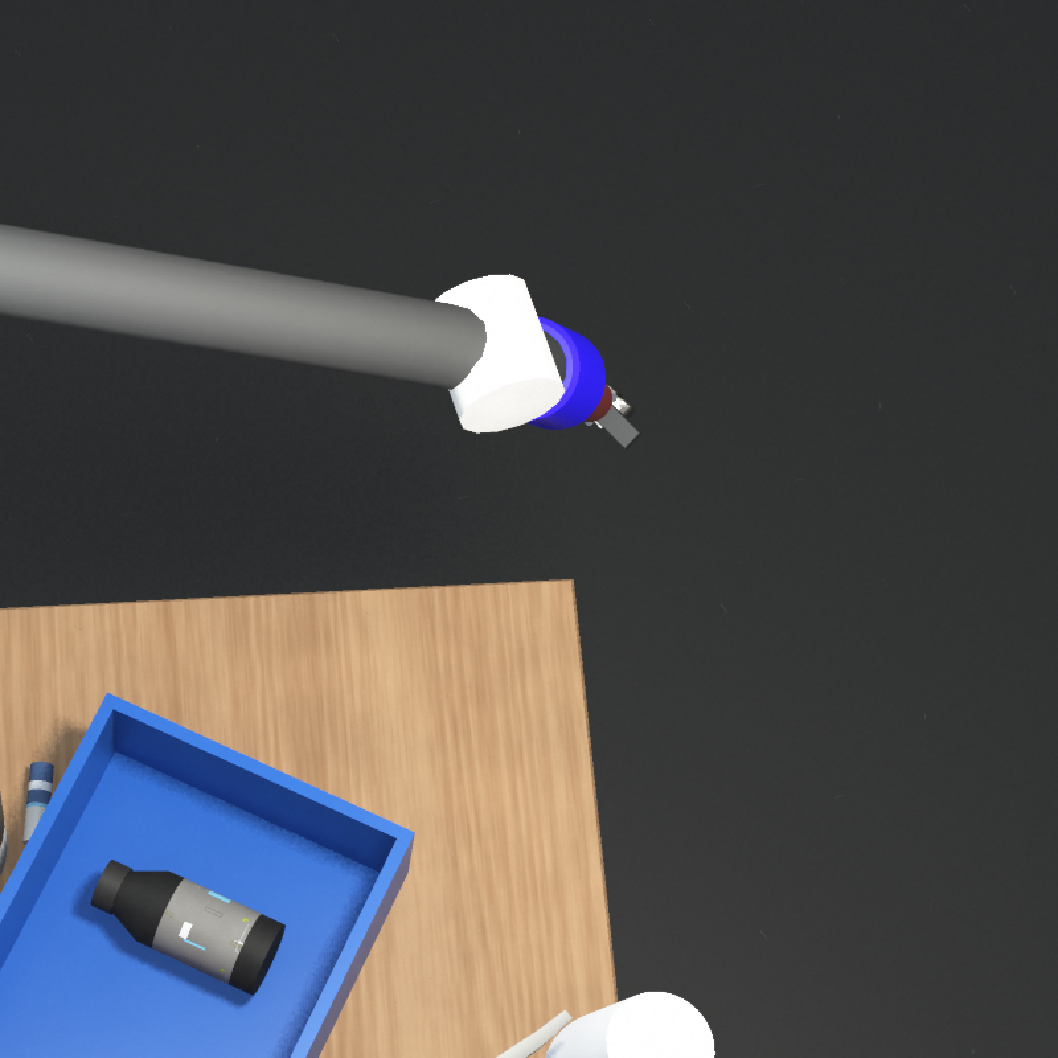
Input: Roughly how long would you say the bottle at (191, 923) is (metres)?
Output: I'd say 0.11 meters.
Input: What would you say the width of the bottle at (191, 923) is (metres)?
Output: It measures about 0.04 meters.
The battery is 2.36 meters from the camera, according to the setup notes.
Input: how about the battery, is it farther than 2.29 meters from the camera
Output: yes
